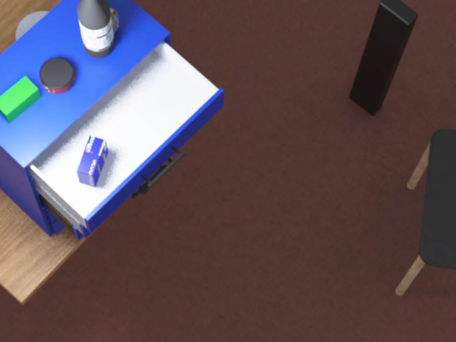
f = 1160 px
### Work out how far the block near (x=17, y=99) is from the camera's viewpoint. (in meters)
About 2.74 m.

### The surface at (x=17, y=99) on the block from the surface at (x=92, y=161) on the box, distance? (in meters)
About 0.23 m, straight-line.

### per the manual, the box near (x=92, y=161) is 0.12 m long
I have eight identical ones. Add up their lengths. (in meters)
That comes to 0.96 m.

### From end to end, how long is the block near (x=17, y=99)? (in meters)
It's 0.11 m long.

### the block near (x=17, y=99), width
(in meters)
0.06 m

